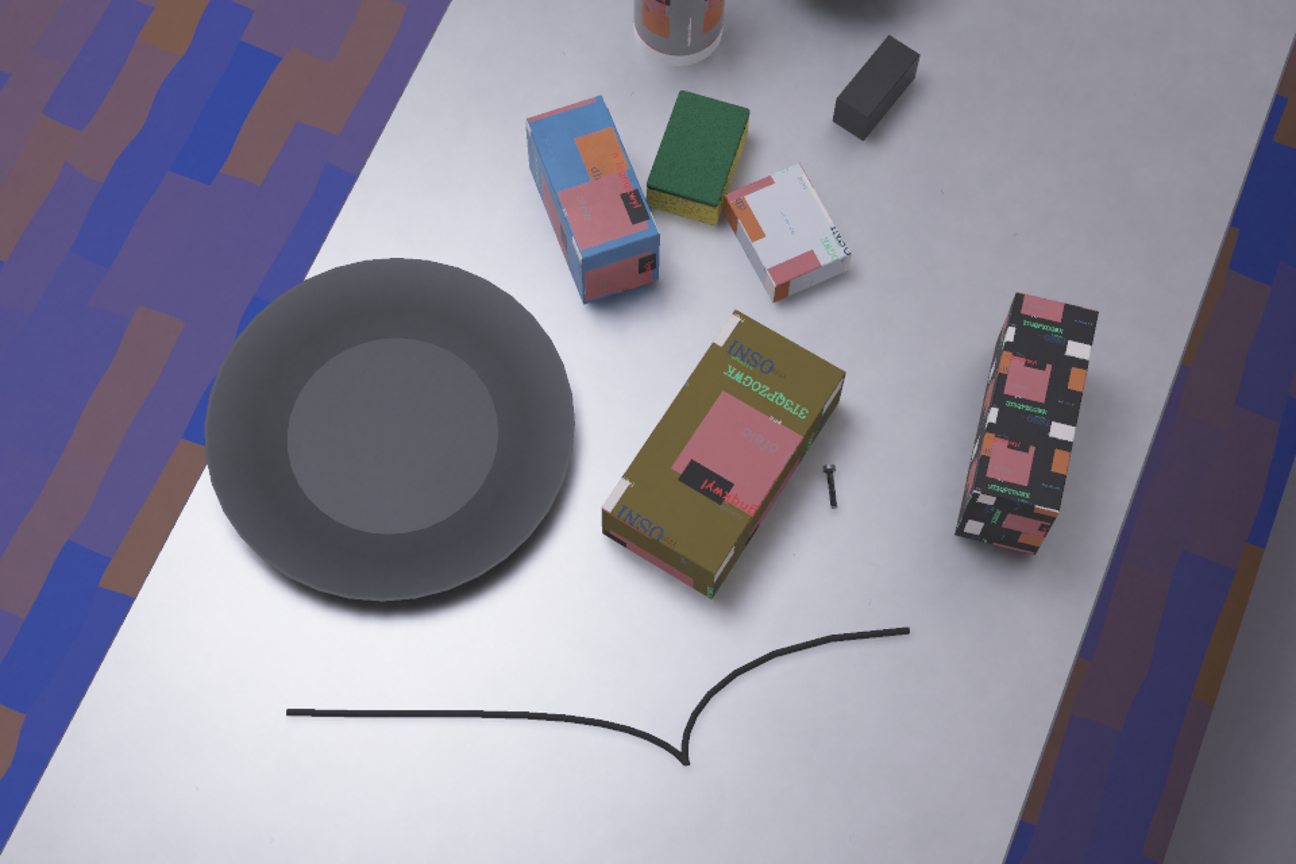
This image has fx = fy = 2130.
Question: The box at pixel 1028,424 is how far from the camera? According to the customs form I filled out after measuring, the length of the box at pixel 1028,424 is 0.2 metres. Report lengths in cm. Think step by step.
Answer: Actual span = 20.0 cm (as stated)
Edge pixels: (1001, 545), (1054, 301)
Span in the image = √((1054 - 1001)² + (545 - 301)²) = 250 px
Distance from the camera = focal length × actual span / span in the image = 2130 × 20.0 / 250 = 170.4 cm
